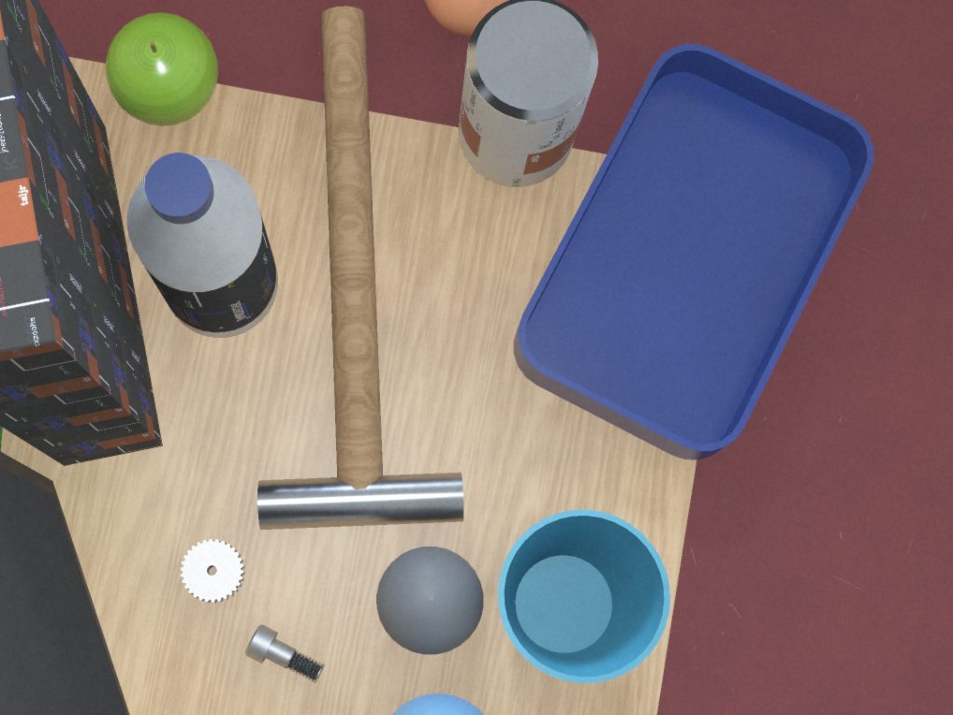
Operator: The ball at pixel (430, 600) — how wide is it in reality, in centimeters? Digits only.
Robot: 5.5
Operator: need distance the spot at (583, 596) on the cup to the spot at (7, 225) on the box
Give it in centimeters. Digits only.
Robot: 40.3
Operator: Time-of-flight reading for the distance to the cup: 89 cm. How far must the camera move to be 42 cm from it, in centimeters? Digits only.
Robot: 47
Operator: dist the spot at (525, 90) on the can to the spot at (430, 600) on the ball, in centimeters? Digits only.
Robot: 26.2
